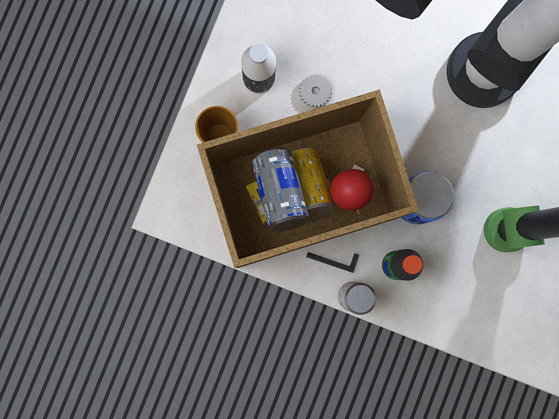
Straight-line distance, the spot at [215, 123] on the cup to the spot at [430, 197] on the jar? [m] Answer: 0.41
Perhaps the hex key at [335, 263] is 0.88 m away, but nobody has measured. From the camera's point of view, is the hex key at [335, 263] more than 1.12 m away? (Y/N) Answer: Y
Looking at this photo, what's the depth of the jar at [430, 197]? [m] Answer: 1.41
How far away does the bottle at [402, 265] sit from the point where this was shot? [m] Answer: 1.37
